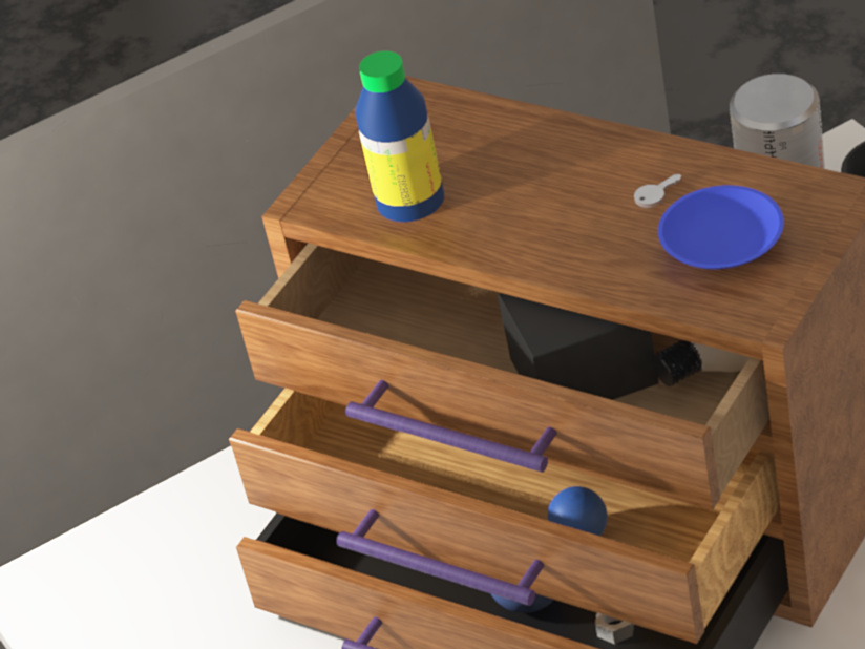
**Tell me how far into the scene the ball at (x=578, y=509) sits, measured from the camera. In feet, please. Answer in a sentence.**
The scene depth at the ball at (x=578, y=509) is 6.3 feet.

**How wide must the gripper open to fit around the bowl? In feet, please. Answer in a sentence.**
In reality, the bowl is 0.3 feet wide.

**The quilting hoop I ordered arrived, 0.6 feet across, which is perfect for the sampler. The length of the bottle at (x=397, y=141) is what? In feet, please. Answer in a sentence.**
The true length of the bottle at (x=397, y=141), not its pixel size, is 0.4 feet.

